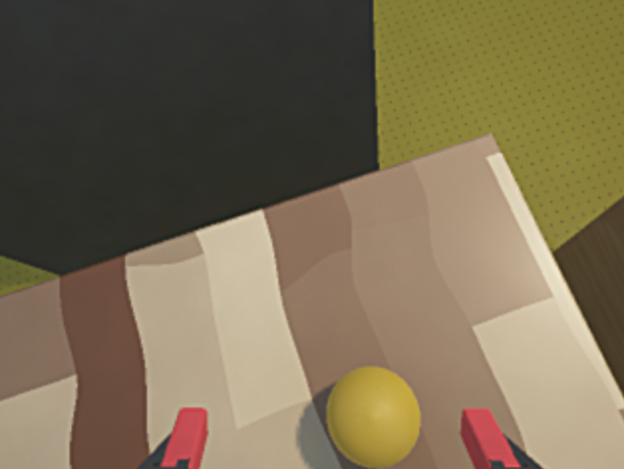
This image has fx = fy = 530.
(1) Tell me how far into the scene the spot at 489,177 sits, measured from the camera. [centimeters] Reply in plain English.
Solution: The spot at 489,177 is at a depth of 30 cm.
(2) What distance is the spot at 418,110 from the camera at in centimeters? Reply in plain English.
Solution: The distance from the camera to the spot at 418,110 is 105.6 cm.
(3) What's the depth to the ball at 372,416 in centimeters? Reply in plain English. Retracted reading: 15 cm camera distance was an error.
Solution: The ball at 372,416 has a depth from the camera of 23.6 cm.
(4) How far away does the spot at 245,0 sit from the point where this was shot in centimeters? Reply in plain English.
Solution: The camera sees the spot at 245,0 at a depth of 48.2 cm.
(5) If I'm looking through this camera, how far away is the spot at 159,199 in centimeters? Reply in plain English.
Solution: The spot at 159,199 is at a depth of 83.8 cm.
